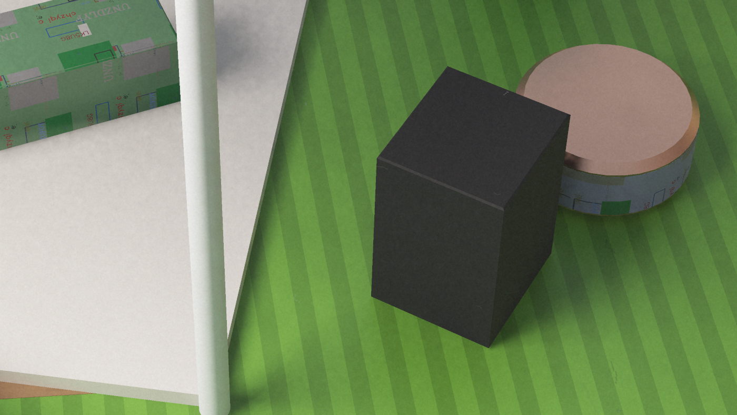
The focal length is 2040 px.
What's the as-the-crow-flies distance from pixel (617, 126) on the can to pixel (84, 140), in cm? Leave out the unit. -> 24.5
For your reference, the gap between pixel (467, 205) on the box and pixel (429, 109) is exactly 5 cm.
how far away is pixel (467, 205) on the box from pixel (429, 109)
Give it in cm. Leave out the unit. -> 5
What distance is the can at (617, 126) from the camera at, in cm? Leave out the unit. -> 91.7
